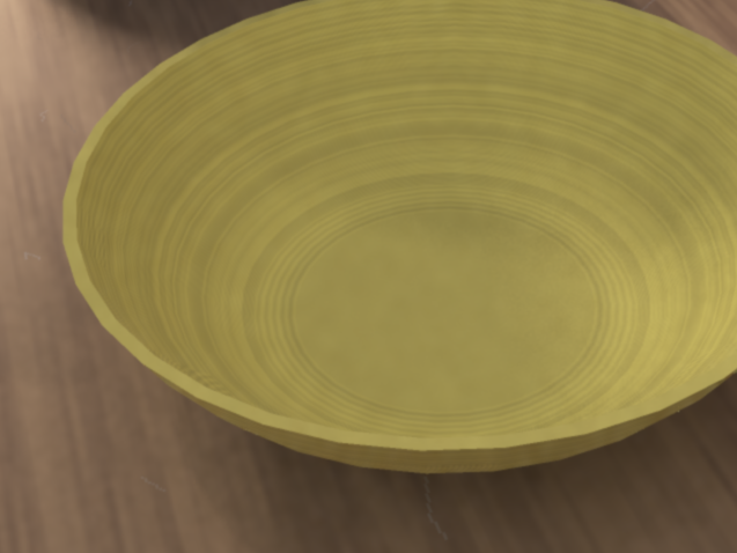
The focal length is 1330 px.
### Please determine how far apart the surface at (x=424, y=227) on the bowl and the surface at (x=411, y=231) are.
about 0.4 cm

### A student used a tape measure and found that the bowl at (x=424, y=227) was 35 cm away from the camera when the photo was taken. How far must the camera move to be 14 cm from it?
21 cm

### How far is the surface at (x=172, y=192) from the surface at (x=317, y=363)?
about 5.8 cm

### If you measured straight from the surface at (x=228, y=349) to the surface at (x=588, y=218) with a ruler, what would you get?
about 10.2 cm

